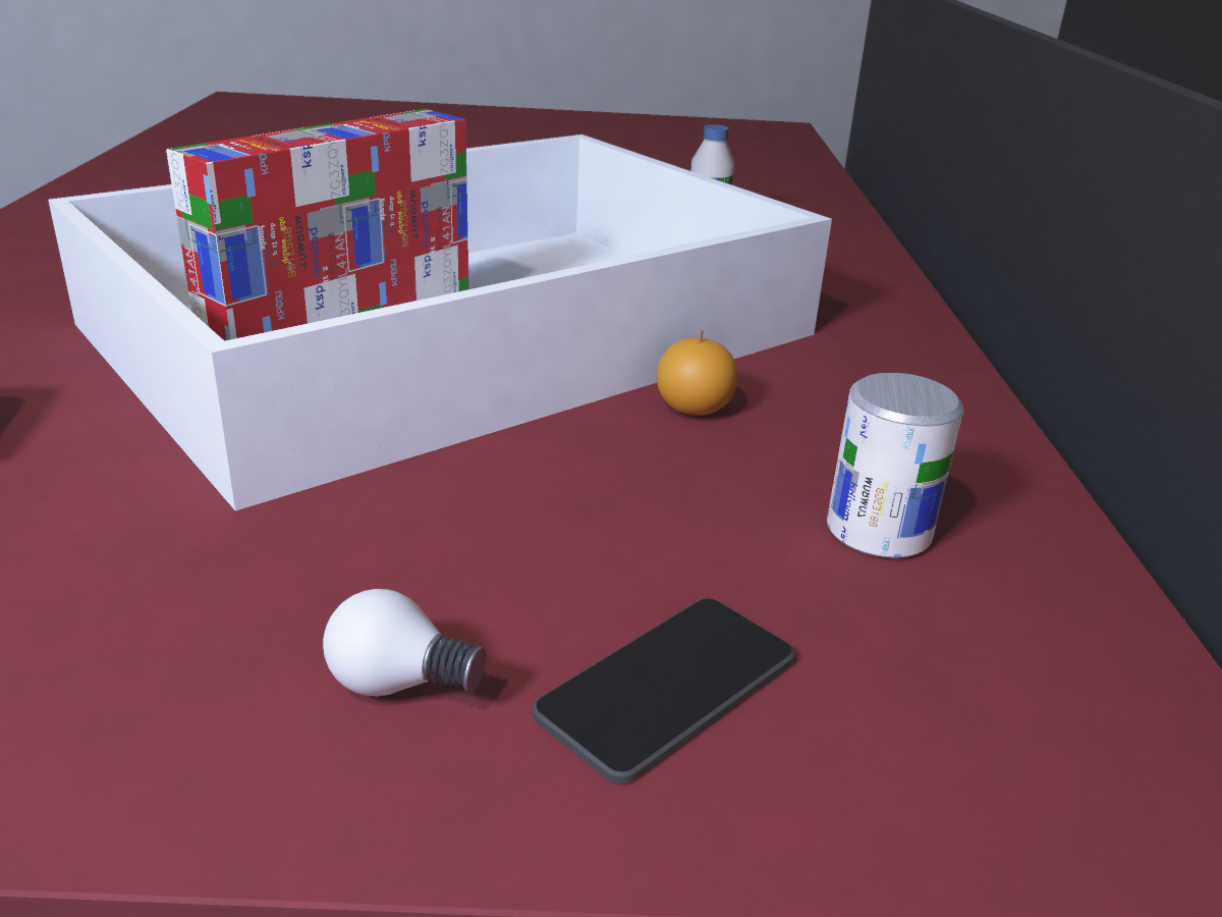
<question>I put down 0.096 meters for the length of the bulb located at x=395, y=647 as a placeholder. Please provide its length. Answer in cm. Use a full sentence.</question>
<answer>The span of the bulb located at x=395, y=647 along its longest direction is 7.6 cm.</answer>
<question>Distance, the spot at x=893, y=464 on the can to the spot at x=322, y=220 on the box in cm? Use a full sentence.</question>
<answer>The spot at x=893, y=464 on the can and the spot at x=322, y=220 on the box are 51 cm apart.</answer>
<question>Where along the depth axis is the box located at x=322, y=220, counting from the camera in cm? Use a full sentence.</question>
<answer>The z-distance from the camera to the box located at x=322, y=220 is 87.4 cm.</answer>
